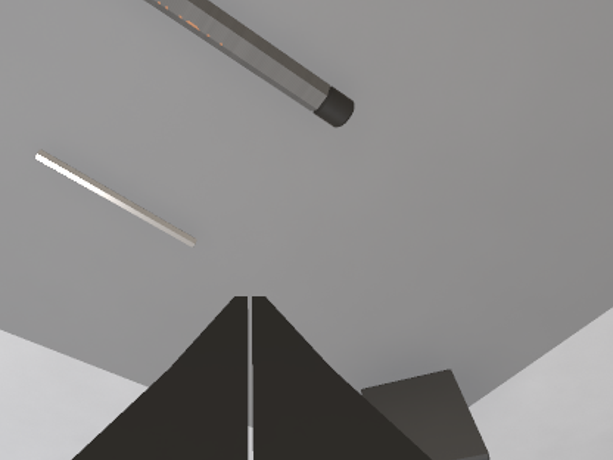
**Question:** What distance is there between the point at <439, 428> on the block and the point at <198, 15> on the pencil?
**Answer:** 0.19 m

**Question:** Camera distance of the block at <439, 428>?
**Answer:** 0.209 m

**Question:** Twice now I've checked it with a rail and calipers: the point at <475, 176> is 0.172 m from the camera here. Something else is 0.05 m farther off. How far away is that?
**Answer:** 0.222 m

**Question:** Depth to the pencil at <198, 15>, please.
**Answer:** 0.122 m

